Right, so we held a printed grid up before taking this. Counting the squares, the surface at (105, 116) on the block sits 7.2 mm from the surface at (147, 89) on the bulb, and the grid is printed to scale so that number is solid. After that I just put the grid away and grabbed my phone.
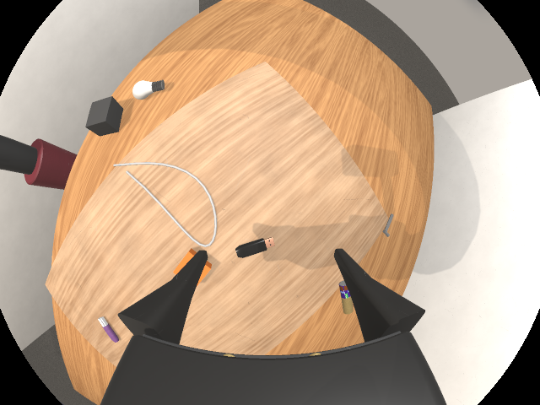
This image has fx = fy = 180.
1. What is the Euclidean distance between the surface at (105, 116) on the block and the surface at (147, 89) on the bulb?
I think there's been a mix-up: it looks like 7.2 centimeters, not 7.2 mm.
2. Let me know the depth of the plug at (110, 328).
15.9 centimeters
